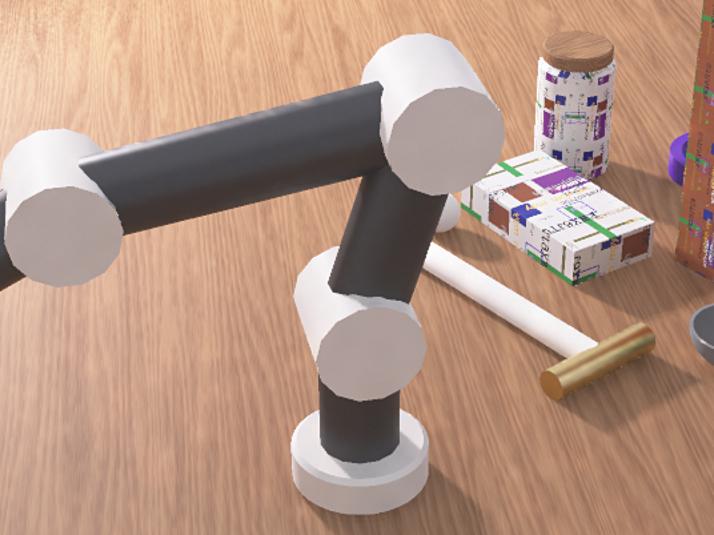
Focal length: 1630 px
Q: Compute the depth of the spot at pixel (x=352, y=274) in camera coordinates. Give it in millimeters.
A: approx. 1137 millimeters
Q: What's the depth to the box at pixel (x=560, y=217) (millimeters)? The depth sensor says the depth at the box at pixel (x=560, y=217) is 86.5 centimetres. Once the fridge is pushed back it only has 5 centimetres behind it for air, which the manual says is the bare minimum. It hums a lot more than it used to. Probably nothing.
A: 865 millimeters
